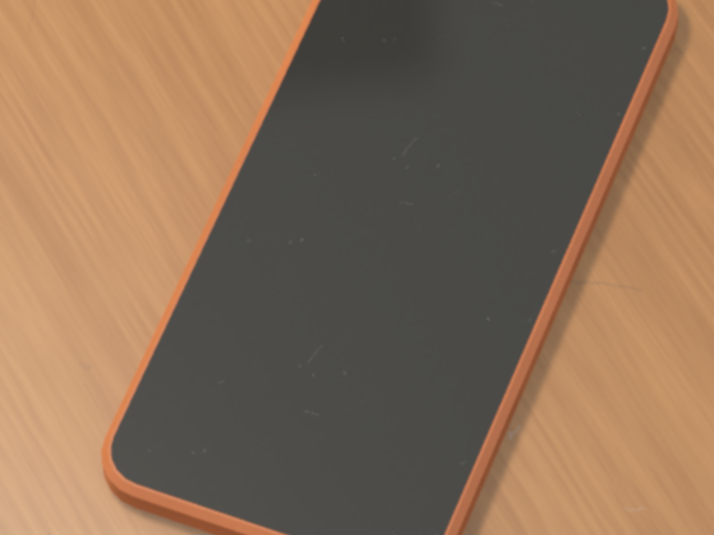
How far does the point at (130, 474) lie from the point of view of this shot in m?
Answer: 0.993 m.
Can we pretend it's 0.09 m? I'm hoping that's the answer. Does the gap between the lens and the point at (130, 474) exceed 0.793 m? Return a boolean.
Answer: True
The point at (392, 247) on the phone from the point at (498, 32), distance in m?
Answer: 0.056 m.
